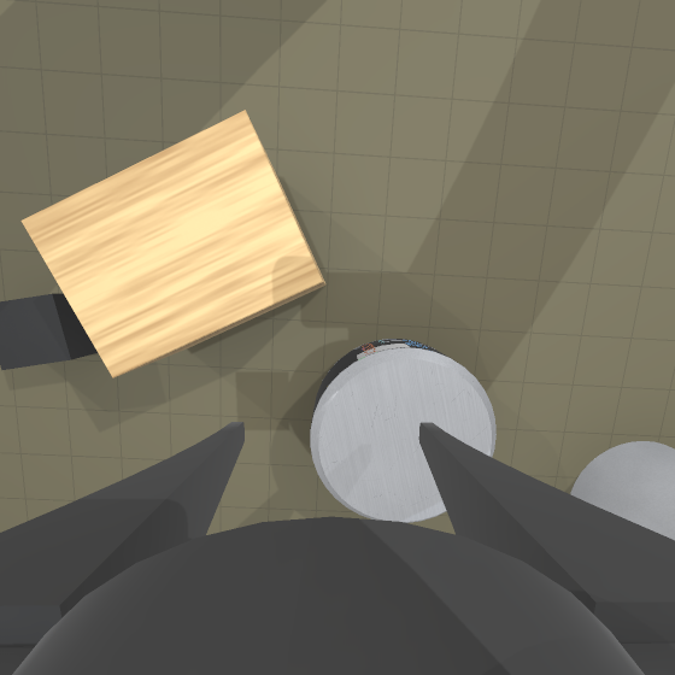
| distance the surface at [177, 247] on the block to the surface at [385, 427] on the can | 11 cm |
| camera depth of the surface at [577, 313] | 16 cm |
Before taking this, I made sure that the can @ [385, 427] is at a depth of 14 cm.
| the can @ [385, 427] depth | 14 cm |
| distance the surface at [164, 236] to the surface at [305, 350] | 9 cm |
